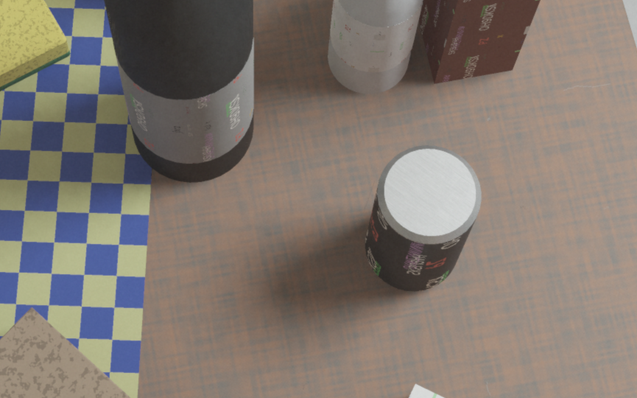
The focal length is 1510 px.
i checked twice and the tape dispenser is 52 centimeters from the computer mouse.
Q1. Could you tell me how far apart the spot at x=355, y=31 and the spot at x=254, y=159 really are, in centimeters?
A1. roughly 13 centimeters

